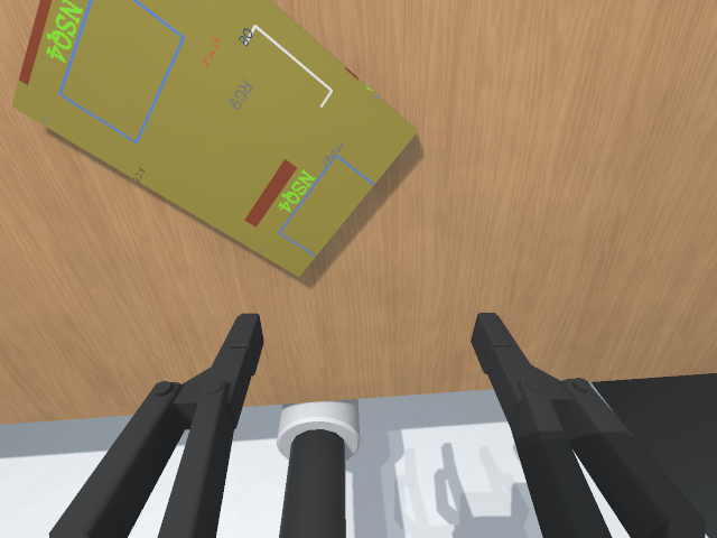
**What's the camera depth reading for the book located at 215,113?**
21.5 centimetres

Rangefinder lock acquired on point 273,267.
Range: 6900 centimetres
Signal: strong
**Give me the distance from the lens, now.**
That 6900 centimetres doesn't fit this picture. I'd estimate 28.5 centimetres.

